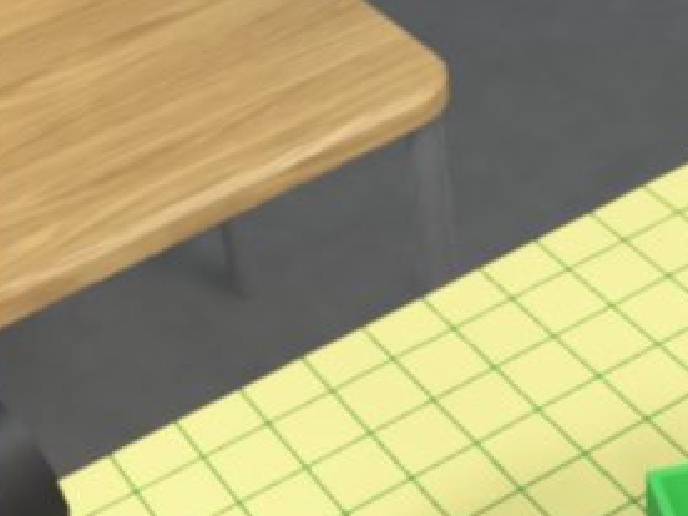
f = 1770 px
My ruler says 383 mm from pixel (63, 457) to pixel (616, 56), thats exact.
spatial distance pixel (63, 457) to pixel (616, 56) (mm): 383
